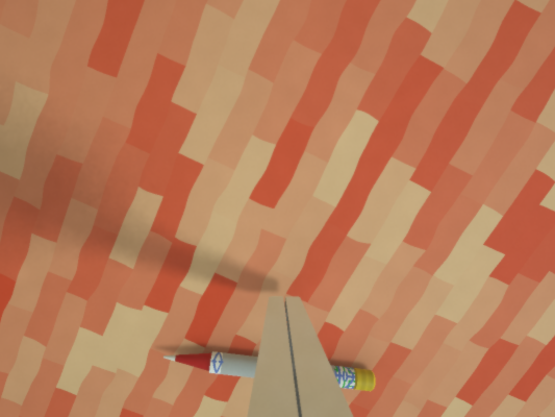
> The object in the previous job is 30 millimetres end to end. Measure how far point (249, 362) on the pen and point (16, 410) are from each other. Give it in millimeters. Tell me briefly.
approx 117 millimetres
